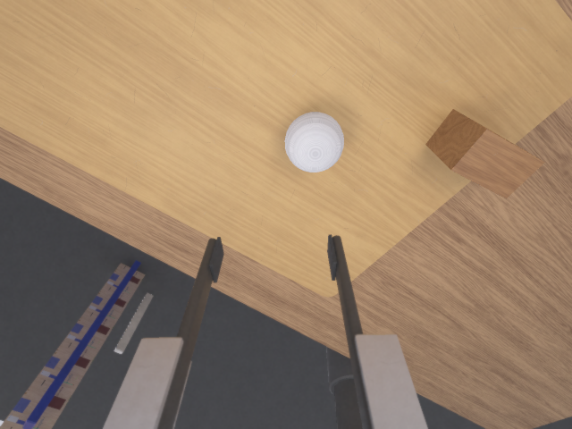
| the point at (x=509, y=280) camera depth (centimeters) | 41.1 |
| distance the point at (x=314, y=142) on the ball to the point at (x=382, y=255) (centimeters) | 20.9 |
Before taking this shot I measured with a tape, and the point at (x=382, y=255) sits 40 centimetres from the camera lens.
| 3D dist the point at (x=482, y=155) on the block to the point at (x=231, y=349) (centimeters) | 228.1 |
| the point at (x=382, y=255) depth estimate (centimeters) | 40 |
